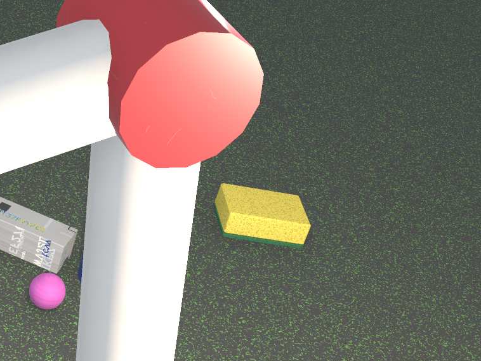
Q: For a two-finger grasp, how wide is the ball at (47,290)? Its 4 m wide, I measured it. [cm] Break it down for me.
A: 4 m can't be right, so I'll go by the picture.
Distance from the camera: about 132.7 cm
Edges: (29, 291), (65, 291)
Span in the image = 65 - 29 = 36 px
Focal length: about 1230 px
Physical span = distance from the camera * span in the image / focal length = 132.7 * 36 / 1230 = 3.9 cm
